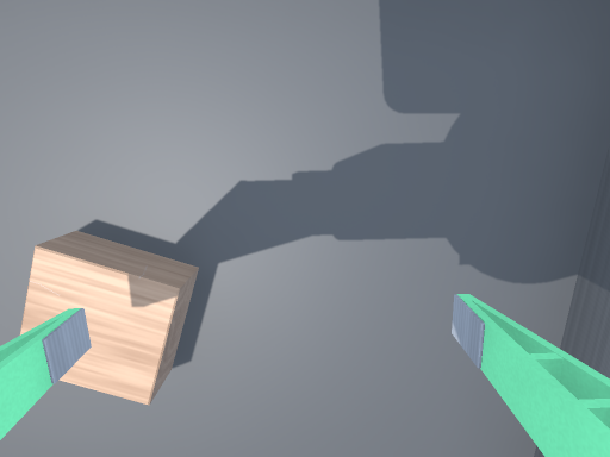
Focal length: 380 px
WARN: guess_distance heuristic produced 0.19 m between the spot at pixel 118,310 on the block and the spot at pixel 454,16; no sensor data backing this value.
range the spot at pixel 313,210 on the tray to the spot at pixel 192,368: 0.08 m
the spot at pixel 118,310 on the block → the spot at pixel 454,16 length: 0.144 m
